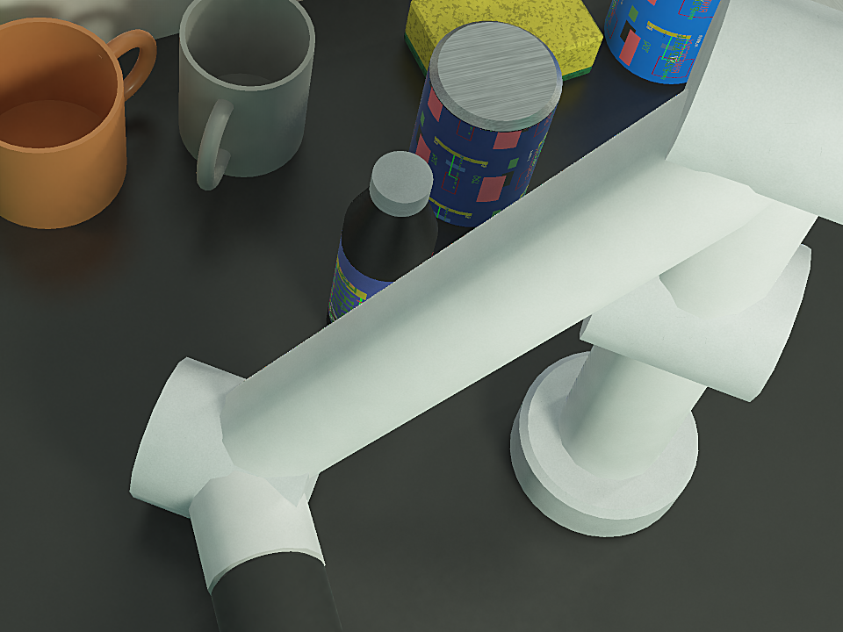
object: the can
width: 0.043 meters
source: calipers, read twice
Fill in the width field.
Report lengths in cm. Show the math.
Physical size ~ 4.3 cm, as given
There's nothing to calculate: the width is 4.3 cm.
